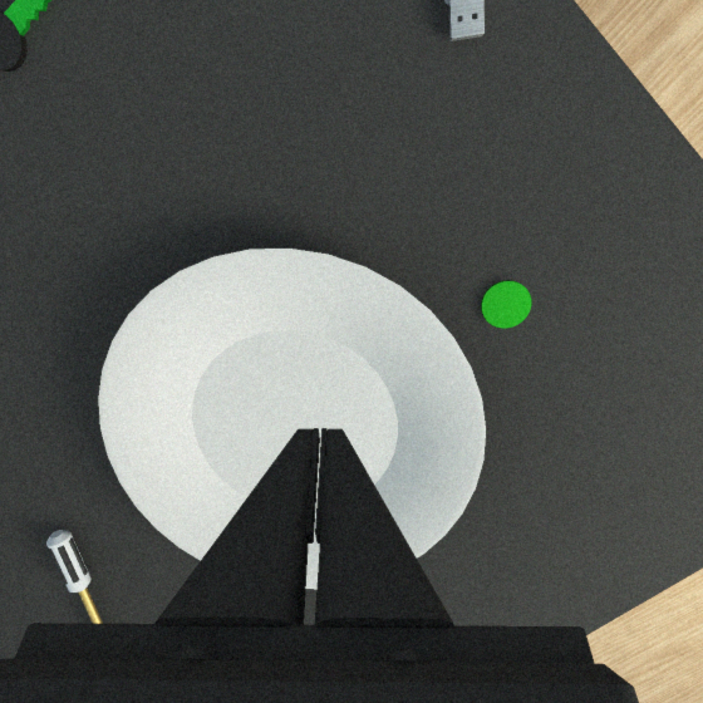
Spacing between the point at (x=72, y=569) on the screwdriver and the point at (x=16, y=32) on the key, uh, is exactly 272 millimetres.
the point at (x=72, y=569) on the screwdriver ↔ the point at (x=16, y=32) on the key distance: 272 millimetres.
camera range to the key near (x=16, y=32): 183 millimetres.
